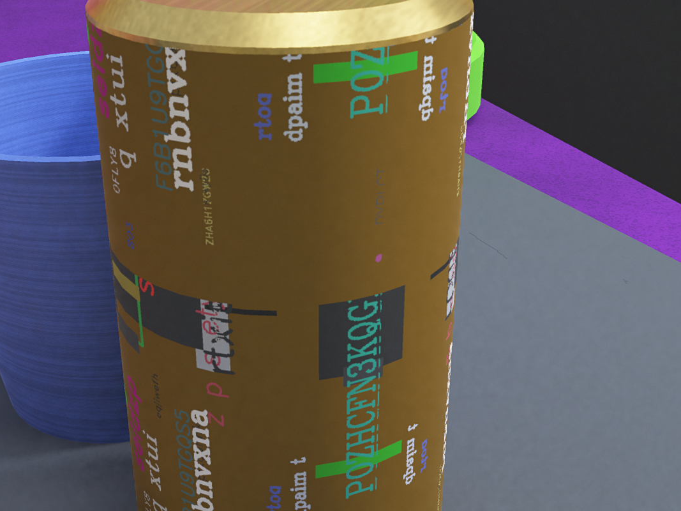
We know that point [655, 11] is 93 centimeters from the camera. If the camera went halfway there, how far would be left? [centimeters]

46.5 centimeters

